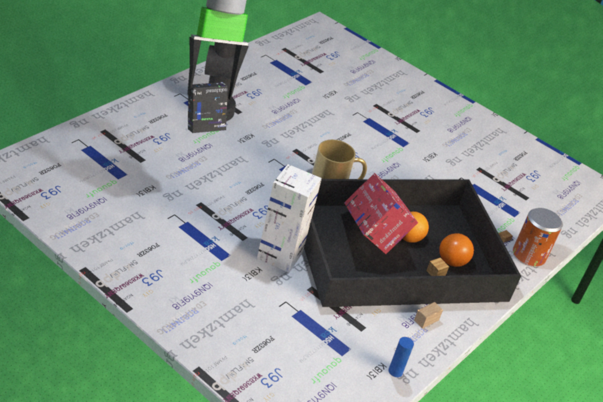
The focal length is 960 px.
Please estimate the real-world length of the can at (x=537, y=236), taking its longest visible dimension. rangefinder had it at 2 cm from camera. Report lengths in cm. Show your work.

2 cm can't be right, so I'll go by the picture.
Distance from the camera: about 203.6 cm
Edges: (524, 264), (549, 210)
Span in pixels = sqrt((549 - 524)^2 + (264 - 210)^2) = 60 px
True span = distance from the camera * span in pixels / focal length = 203.6 * 60 / 960 = 12.7 cm
